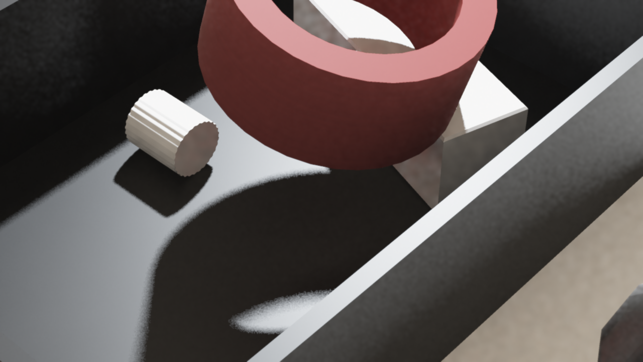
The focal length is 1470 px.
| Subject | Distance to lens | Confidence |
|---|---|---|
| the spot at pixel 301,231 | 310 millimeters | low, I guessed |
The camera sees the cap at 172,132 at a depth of 576 millimeters.
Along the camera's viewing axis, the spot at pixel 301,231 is 569 millimeters out.
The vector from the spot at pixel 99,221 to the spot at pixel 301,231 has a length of 79 millimeters.
